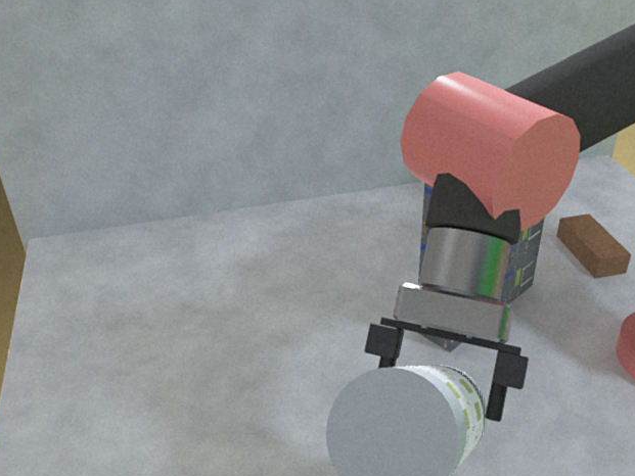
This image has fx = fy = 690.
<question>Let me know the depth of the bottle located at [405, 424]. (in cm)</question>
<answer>38.4cm.</answer>
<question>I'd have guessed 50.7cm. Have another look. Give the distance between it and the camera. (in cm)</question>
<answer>38.4cm.</answer>
